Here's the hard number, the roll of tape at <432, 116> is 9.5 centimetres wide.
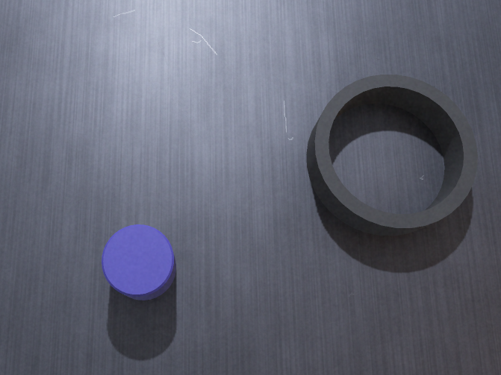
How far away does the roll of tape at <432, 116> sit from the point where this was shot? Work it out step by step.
True span ≈ 9.5 cm (from the question)
Edges: (315, 191), (464, 117)
Span in the image = √((464 − 315)² + (191 − 117)²) = 166 px
Focal length ≈ 530 px
Distance from the camera = focal length × true span / span in the image = 530 × 9.5 / 166 = 30.3 cm
